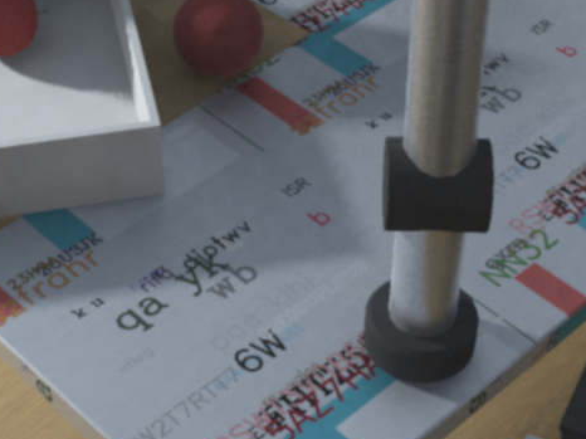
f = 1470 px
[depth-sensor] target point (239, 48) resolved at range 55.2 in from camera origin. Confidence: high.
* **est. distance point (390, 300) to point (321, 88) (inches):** 13.2
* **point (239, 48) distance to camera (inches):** 55.2
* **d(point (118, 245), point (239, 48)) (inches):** 9.6
